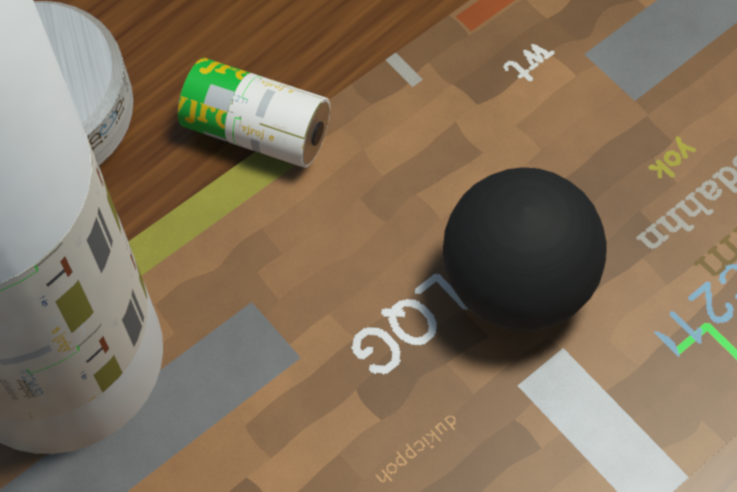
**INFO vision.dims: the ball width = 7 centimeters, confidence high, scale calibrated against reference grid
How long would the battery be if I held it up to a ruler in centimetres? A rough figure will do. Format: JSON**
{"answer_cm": 7}

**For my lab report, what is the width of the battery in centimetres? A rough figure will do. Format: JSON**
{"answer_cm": 3}

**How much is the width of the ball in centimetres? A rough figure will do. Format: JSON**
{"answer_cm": 7}

